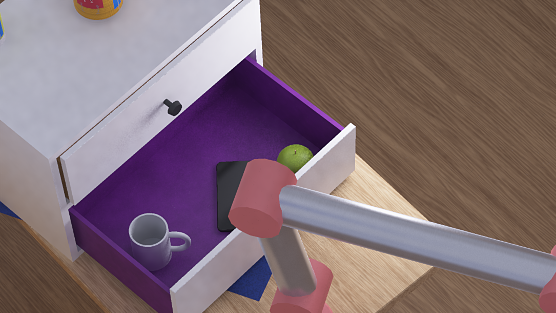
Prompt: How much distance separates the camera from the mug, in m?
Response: 3.29m

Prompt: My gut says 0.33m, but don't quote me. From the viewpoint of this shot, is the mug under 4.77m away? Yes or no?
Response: yes

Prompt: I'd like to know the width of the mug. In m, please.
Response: 0.09m

